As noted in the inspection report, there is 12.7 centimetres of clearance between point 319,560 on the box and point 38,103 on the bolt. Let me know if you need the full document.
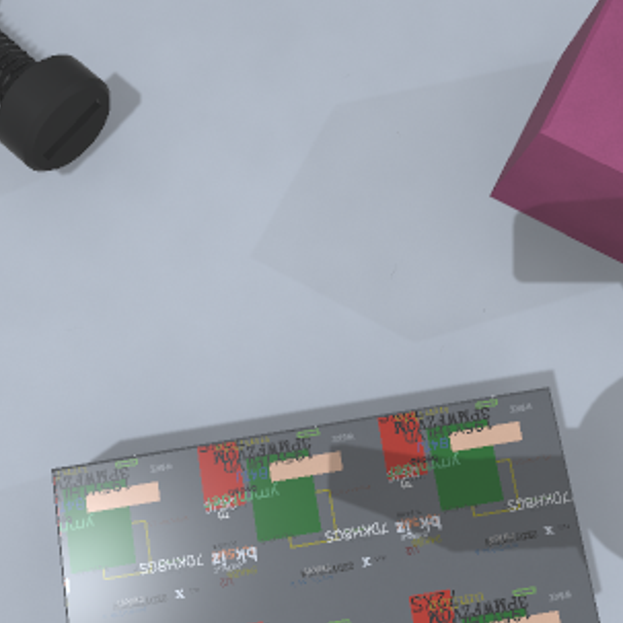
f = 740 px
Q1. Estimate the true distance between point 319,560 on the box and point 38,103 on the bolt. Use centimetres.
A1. 12.7 centimetres

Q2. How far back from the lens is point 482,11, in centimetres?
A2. 21.8 centimetres

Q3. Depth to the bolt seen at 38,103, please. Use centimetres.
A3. 18.1 centimetres

